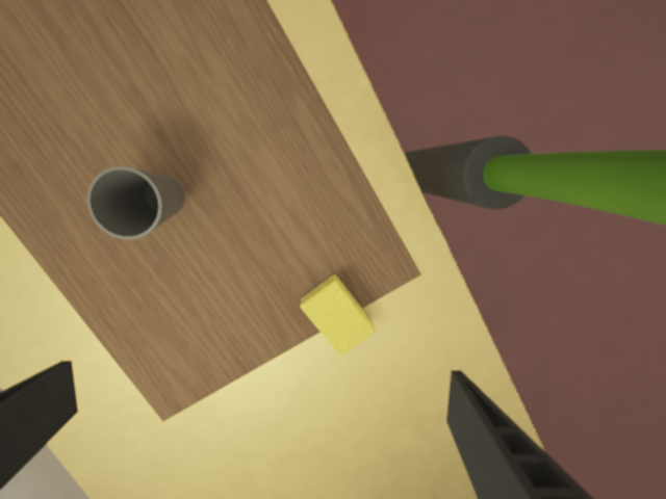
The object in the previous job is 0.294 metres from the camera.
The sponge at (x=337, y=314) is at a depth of 0.493 metres.
